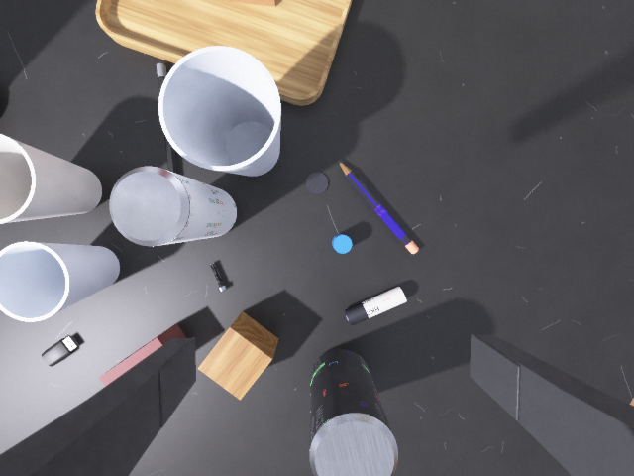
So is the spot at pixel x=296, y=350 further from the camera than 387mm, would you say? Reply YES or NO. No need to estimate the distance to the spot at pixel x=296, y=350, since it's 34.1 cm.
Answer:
NO
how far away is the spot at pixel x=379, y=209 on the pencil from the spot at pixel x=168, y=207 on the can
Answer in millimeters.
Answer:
I get 207mm.
